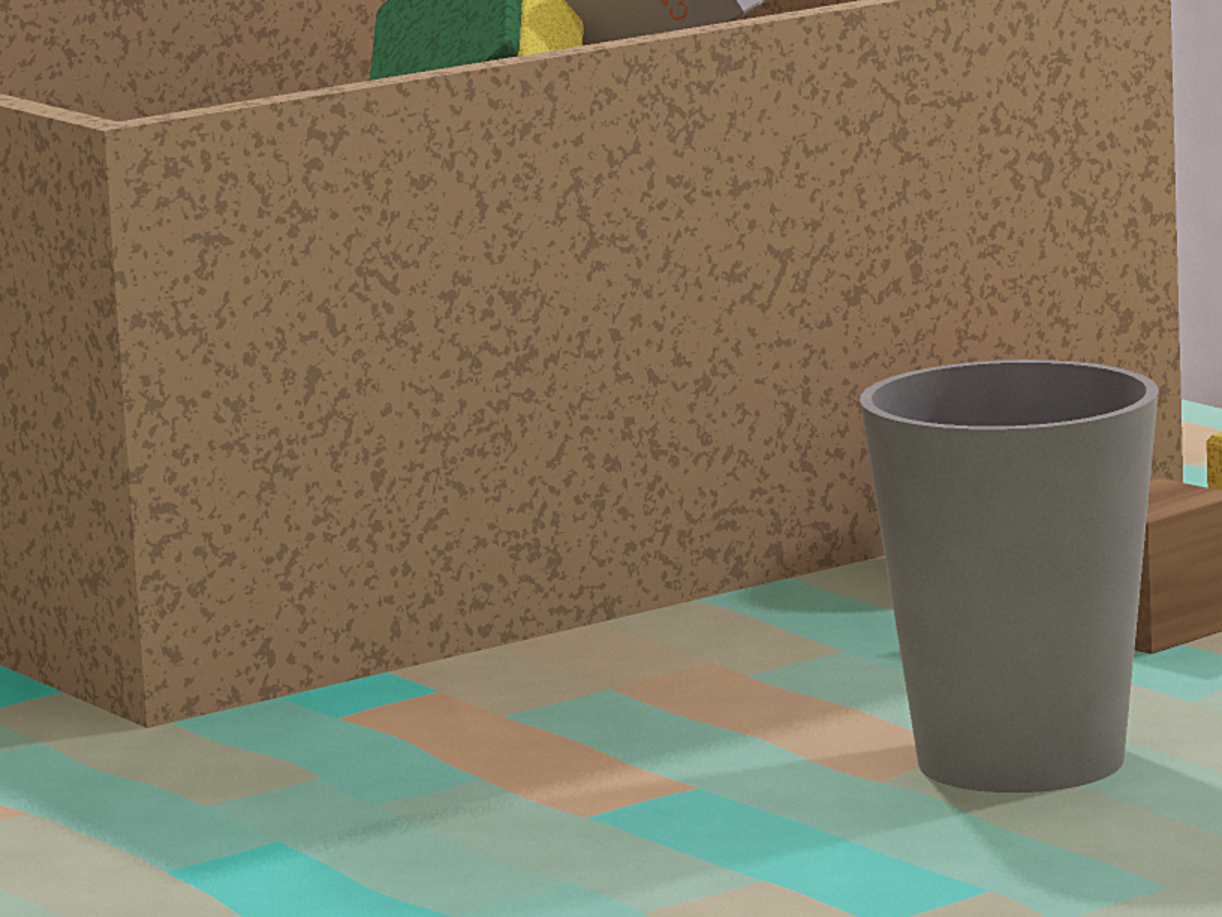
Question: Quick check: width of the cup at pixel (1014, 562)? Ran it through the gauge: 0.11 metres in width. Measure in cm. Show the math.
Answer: Physical span = 11.0 cm (from the question)
No estimate is needed, so the answer is 11.0 cm.
